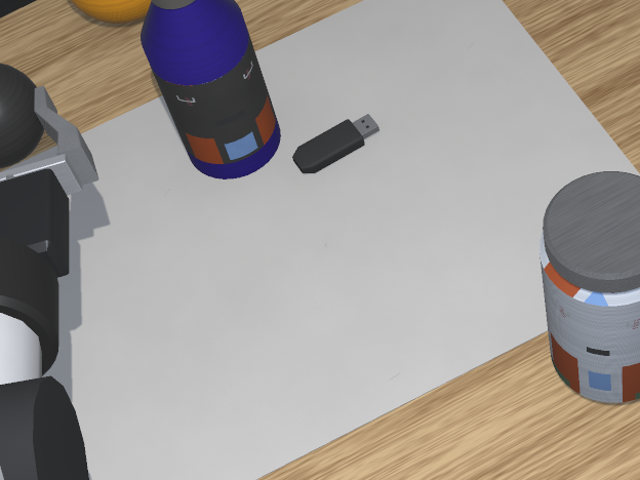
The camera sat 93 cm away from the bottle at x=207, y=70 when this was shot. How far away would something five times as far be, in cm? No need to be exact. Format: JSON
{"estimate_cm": 465}
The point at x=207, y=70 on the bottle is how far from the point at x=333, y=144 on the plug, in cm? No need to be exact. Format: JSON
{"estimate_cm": 12}
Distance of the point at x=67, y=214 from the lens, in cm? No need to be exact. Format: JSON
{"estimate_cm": 86}
